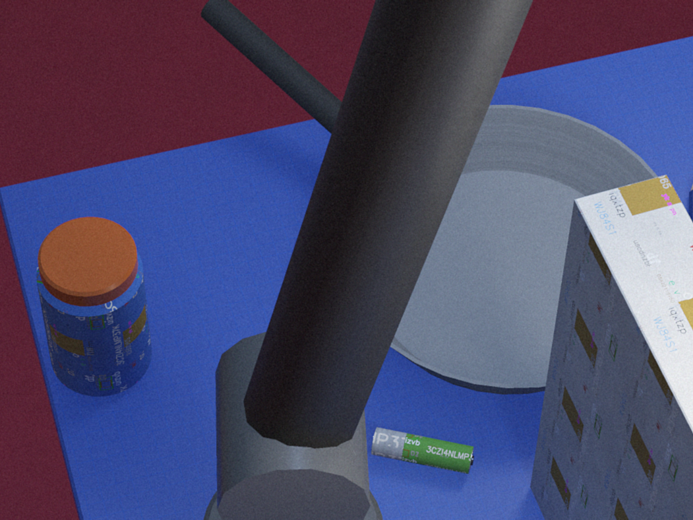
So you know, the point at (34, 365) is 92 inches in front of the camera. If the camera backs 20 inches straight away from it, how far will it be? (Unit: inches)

112 inches

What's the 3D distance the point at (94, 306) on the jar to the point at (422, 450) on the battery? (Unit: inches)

9.1 inches

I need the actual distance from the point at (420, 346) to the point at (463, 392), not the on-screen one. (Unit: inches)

1.8 inches

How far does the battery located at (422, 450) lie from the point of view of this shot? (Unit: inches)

55.9 inches

